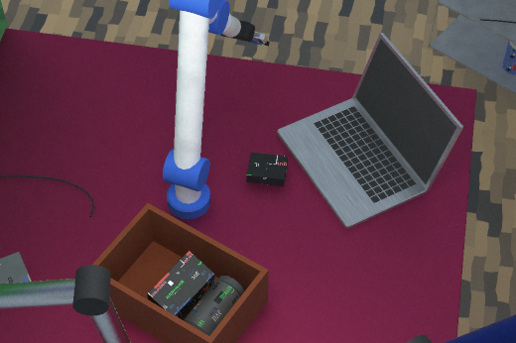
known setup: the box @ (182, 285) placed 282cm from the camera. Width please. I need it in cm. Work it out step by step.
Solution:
Distance from the camera ≈ 282.0 cm (as stated)
Endpoints: (166, 272), (196, 300)
Apparent size = √((196 − 166)² + (300 − 272)²) = 41 px
Focal length ≈ 1040 px
Actual size = distance from the camera × apparent size ÷ focal length = 282.0 × 41 ÷ 1040 = 11.1 cm
